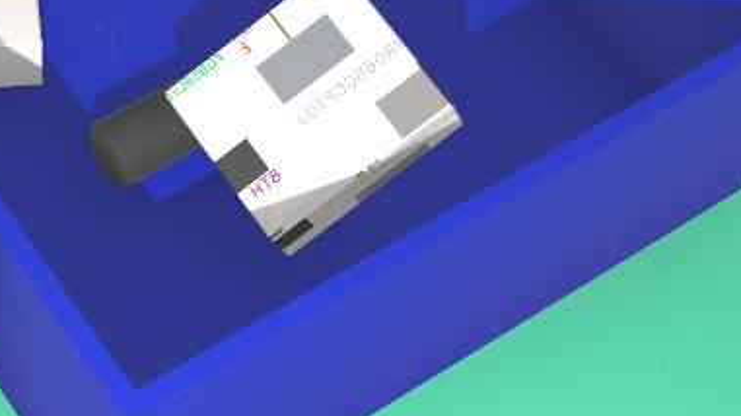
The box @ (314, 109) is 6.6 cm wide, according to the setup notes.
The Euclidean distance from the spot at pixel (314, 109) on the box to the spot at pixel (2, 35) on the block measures 11 cm.
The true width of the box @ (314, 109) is 6.6 cm.
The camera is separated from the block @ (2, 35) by 64.9 cm.
